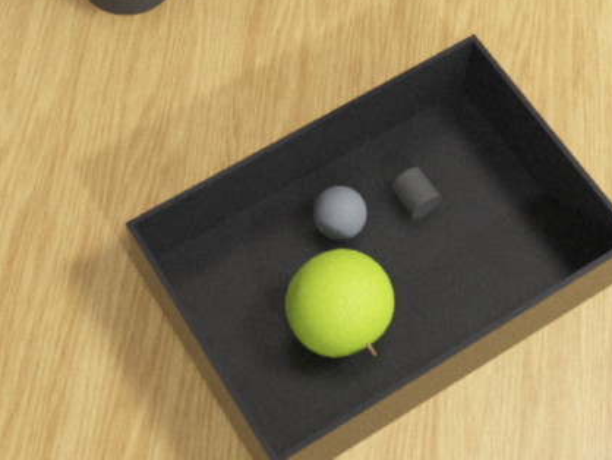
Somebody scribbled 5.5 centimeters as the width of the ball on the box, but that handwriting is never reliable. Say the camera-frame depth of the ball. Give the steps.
Physical size ≈ 3.8 cm
Edges: (314, 213), (365, 213)
Apparent size = 365 − 314 = 51 px
Focal length ≈ 1350 px
Distance = focal length × physical size ÷ apparent size = 1350 × 3.8 ÷ 51 = 100.6 cm
